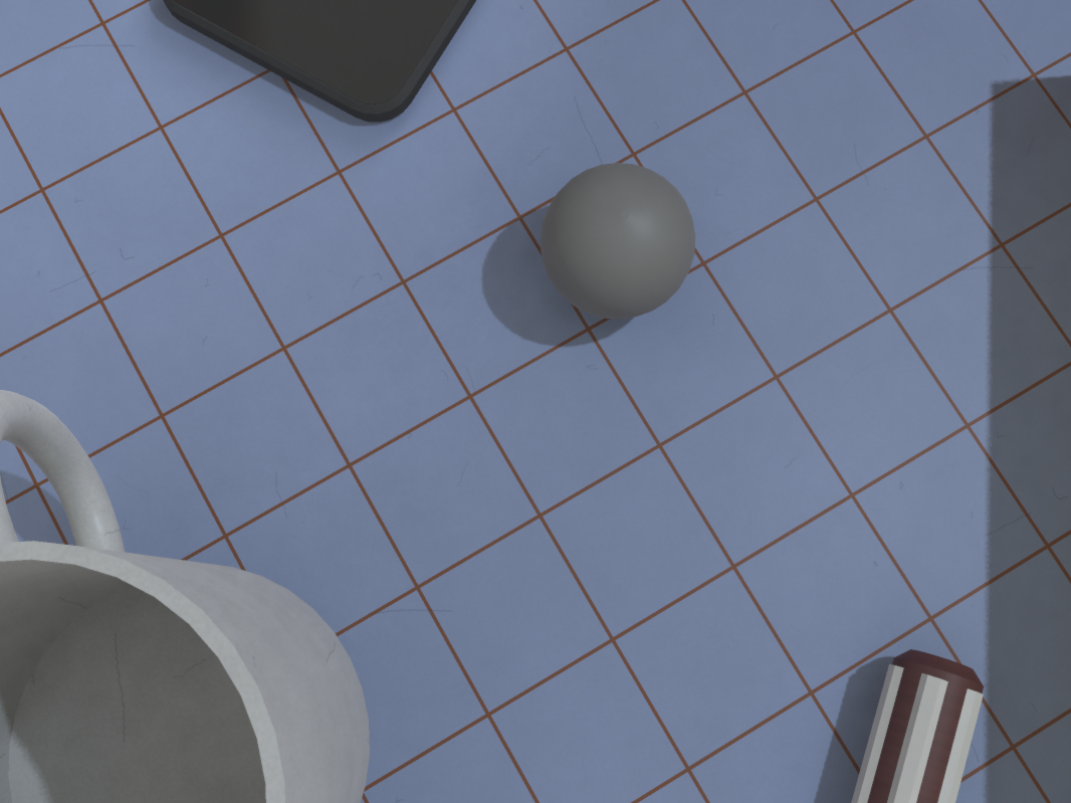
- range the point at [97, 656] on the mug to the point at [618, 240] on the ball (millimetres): 159
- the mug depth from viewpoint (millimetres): 262
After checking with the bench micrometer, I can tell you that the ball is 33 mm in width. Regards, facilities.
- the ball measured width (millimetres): 33
